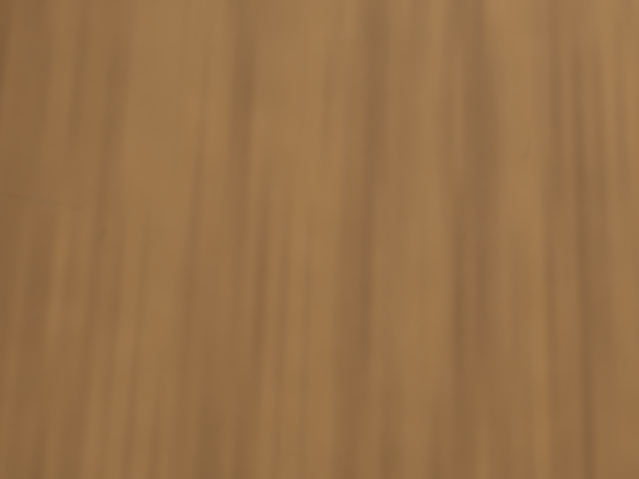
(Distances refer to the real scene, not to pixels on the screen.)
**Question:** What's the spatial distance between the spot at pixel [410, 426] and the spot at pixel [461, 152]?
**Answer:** 4.7 cm

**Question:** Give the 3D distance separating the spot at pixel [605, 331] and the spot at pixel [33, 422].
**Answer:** 9.1 cm

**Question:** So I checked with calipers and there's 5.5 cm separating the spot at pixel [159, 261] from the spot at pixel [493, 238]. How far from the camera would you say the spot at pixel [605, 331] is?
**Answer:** 14.2 cm

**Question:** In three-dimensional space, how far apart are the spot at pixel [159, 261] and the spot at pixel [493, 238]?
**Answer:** 5.5 cm

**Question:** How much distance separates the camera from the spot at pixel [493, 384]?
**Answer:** 14 cm

